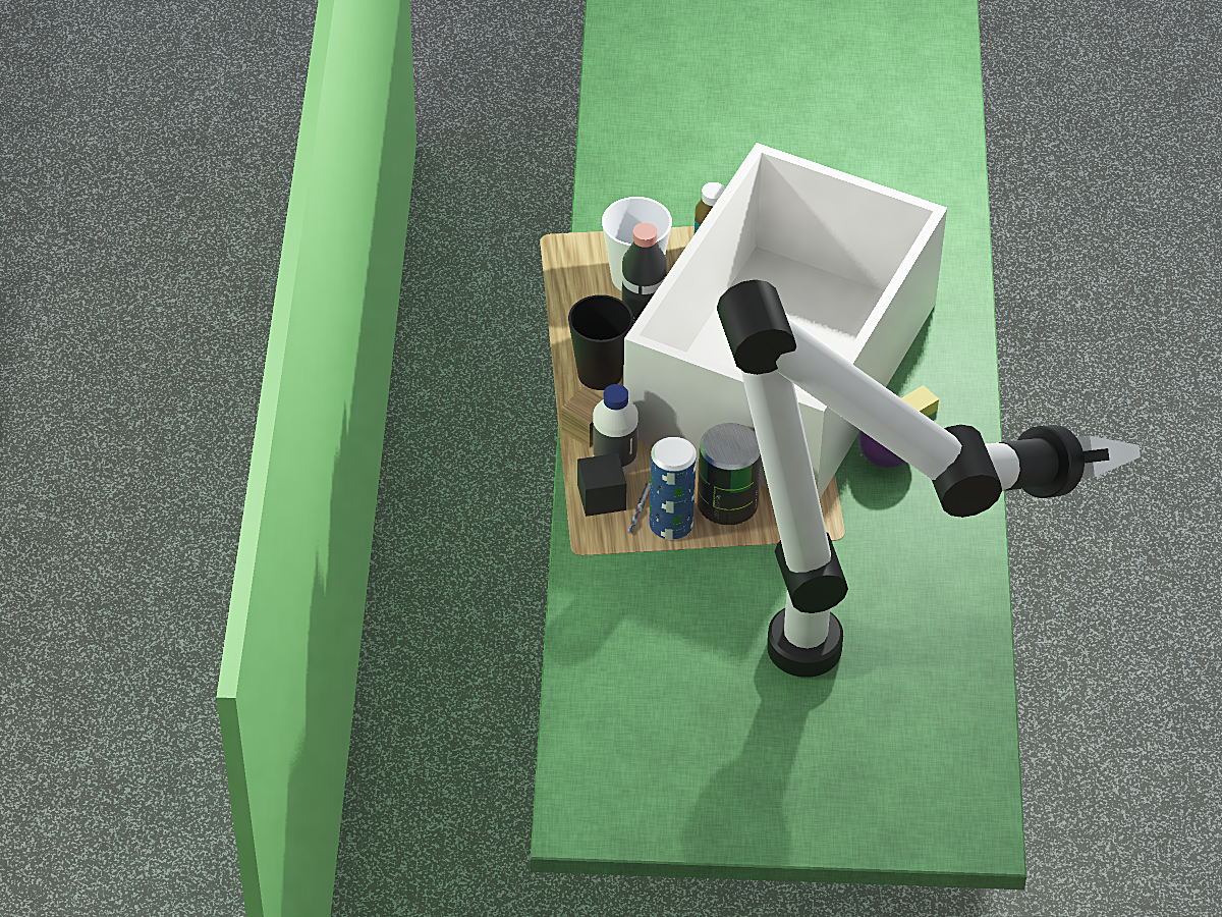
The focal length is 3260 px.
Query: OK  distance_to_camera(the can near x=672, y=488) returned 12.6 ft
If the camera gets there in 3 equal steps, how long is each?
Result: It works out to 4.2 ft.
